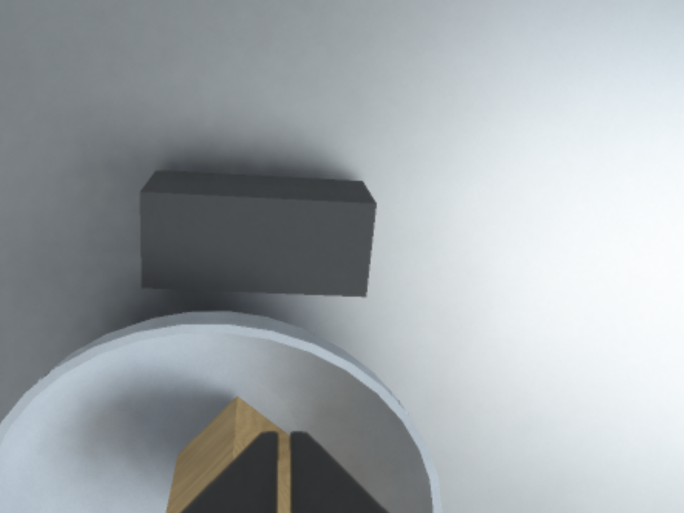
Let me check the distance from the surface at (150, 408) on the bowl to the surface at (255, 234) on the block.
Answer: approximately 9.9 cm
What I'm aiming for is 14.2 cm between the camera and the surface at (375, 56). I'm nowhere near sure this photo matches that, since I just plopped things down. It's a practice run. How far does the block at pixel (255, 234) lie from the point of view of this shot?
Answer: approximately 20.3 cm
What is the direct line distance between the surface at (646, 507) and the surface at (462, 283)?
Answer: approximately 15 cm
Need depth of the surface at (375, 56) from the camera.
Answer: approximately 21.8 cm
